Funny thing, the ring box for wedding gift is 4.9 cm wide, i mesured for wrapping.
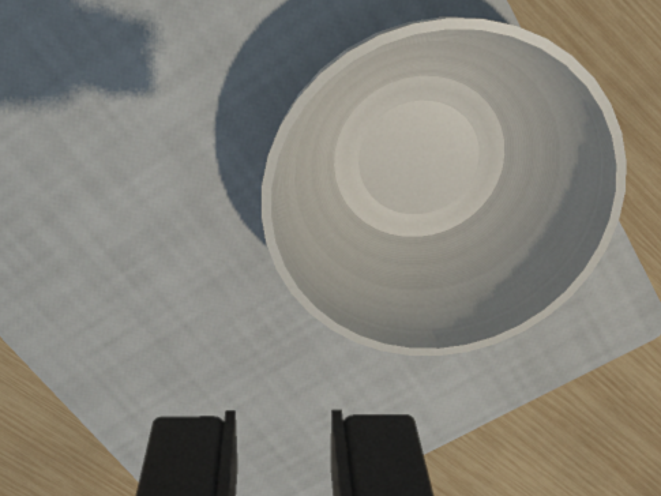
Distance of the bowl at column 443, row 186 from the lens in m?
Maybe 0.288 metres.
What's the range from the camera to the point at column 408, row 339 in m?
The depth is 0.273 metres.
